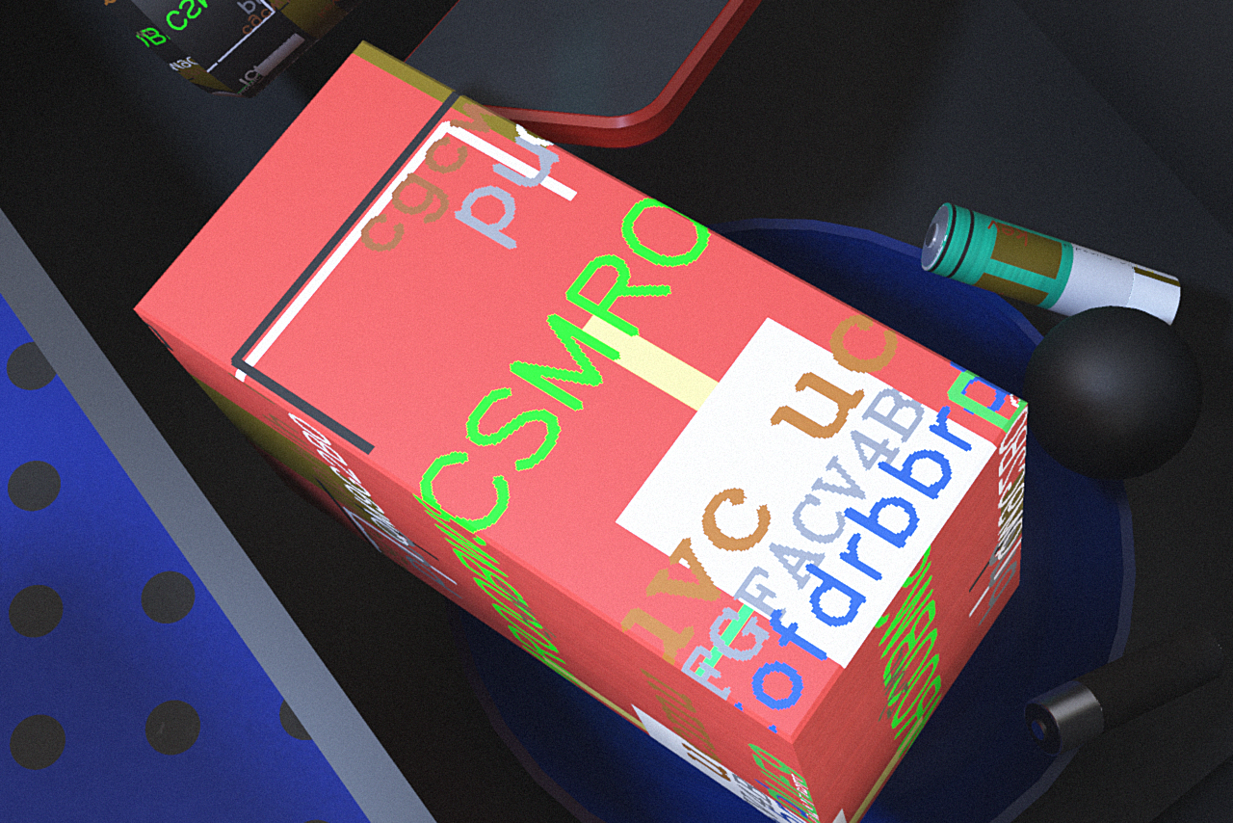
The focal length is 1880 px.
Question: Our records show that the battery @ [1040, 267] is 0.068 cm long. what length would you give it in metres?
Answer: Roughly 0.068 meters. The 0.068 cm figure must have the wrong number or unit.

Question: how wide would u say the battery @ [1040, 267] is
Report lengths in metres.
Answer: 0.018 meters.

